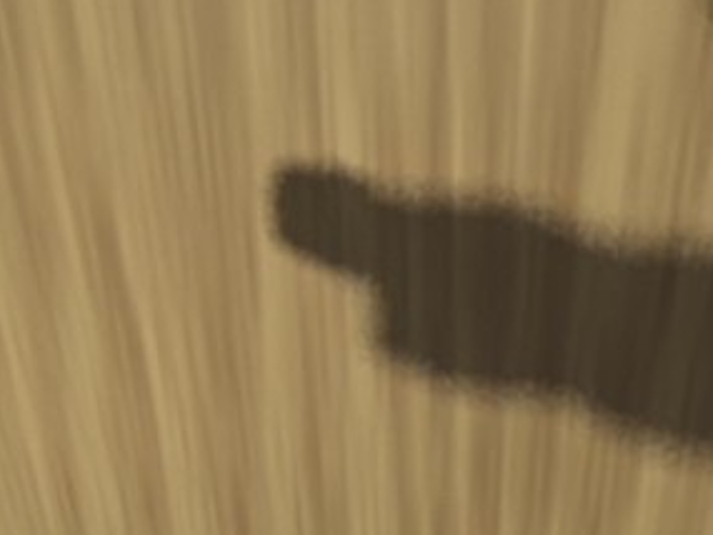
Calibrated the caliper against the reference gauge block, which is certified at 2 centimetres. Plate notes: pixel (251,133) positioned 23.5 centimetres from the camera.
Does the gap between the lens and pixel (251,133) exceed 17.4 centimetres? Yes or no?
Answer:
Yes.
